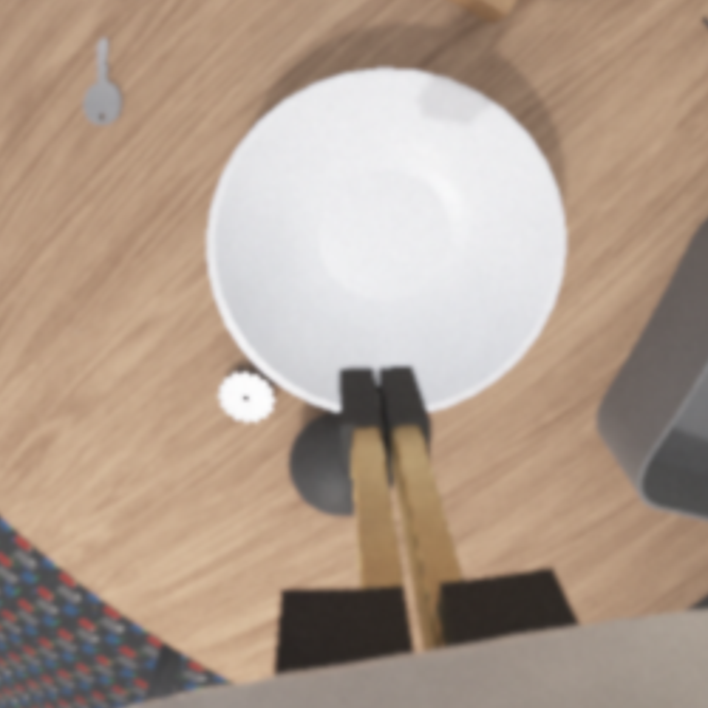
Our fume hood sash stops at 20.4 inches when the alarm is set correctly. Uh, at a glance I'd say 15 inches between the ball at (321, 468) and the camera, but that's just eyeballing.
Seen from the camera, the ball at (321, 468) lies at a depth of 11.3 inches.
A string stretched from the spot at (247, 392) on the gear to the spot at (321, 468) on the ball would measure 2.7 inches.
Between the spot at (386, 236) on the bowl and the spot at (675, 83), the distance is 8.1 inches.
